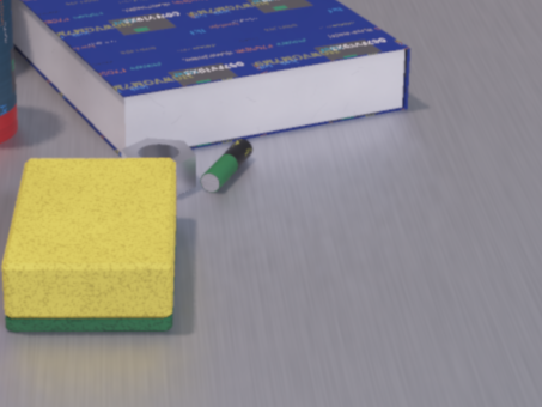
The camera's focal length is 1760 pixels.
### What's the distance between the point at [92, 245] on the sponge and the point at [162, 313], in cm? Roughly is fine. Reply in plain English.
The 3D distance between the point at [92, 245] on the sponge and the point at [162, 313] comes to 4 centimeters.

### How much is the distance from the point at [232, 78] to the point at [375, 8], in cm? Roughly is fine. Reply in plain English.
Taking depth into account, the point at [232, 78] and the point at [375, 8] are 22 centimeters apart.

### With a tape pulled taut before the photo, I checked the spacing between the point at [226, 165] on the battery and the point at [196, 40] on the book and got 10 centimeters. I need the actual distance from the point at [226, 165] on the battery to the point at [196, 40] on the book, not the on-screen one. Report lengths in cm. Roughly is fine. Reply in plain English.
As the crow flies, the point at [226, 165] on the battery to the point at [196, 40] on the book is 10 centimeters.

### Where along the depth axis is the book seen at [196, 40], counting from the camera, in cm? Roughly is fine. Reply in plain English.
The book seen at [196, 40] is at a depth of 87 centimeters.

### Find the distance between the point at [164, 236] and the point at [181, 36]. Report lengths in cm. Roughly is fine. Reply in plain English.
The straight-line distance between the point at [164, 236] and the point at [181, 36] is 21 centimeters.

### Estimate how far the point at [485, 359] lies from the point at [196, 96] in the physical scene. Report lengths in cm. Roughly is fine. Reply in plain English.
As the crow flies, the point at [196, 96] to the point at [485, 359] is 23 centimeters.

